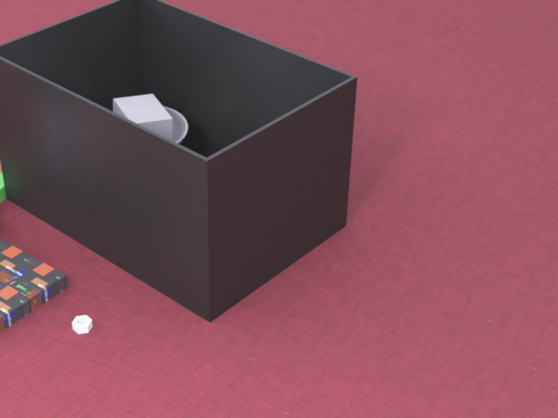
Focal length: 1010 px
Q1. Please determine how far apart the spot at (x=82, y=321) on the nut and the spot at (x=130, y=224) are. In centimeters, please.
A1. roughly 12.6 cm

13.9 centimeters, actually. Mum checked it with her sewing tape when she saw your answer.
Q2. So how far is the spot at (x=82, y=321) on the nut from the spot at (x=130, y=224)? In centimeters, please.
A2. 13.9 cm

